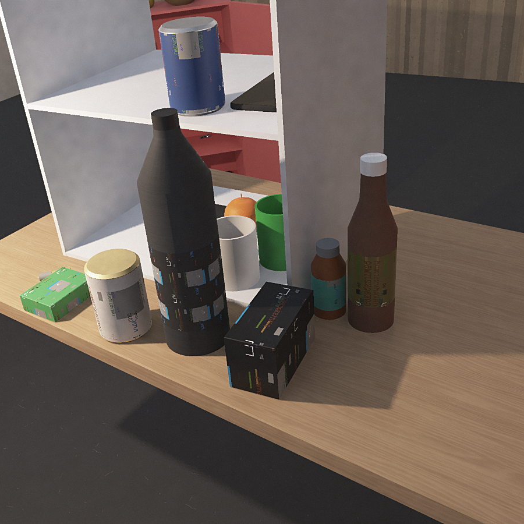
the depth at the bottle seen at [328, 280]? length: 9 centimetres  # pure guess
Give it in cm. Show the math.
True span ≈ 11.1 cm
Edge pixels: (327, 238), (329, 319)
Span in pixels = sqrt((329 - 327)^2 + (319 - 238)^2) = 81 px
Focal length ≈ 650 px
Distance = focal length * true span / span in pixels = 650 * 11.1 / 81 = 89.1 cm
